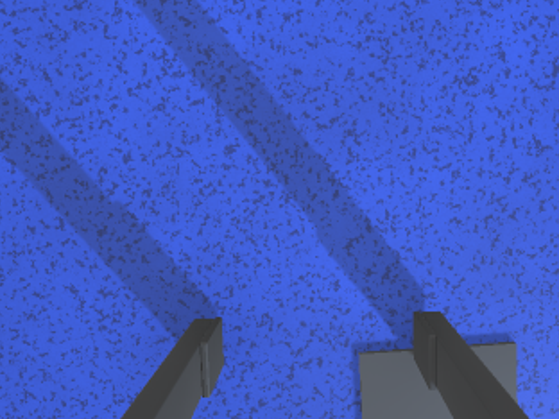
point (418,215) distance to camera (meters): 0.161
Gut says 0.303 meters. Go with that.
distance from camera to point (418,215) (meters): 0.161
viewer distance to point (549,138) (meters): 0.157
